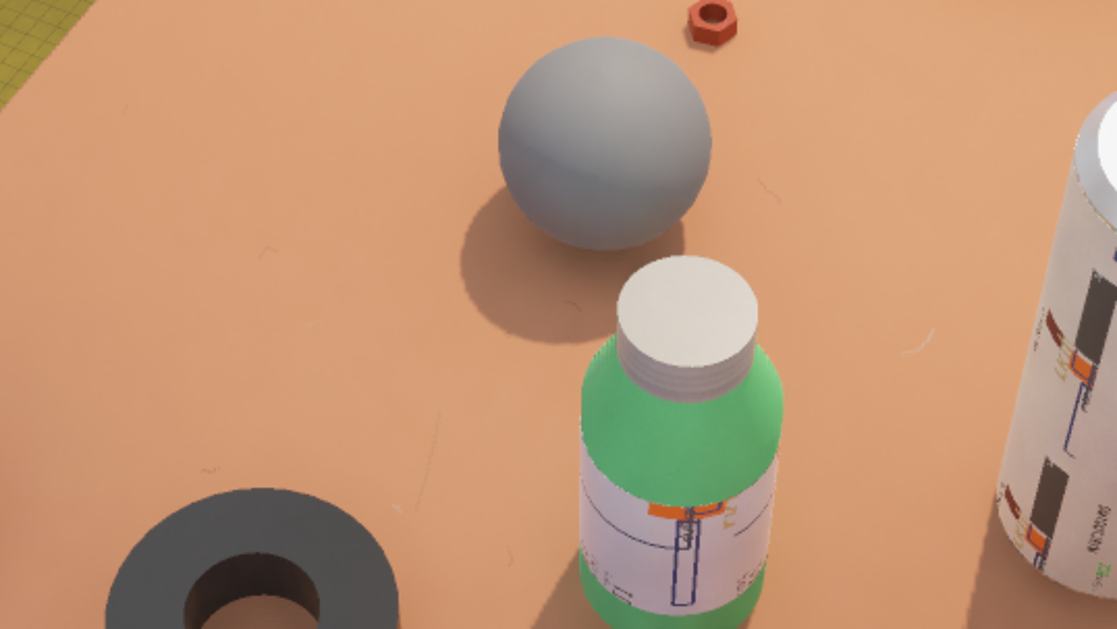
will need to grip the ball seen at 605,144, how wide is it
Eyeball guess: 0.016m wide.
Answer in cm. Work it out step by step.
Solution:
Depth ≈ 65.0 cm
Opposite edges: (499, 144), (711, 144)
Apparent size = 711 - 499 = 212 px
Focal length ≈ 2490 px
Real size = depth * apparent size / focal length = 65.0 * 212 / 2490 = 5.5 cm
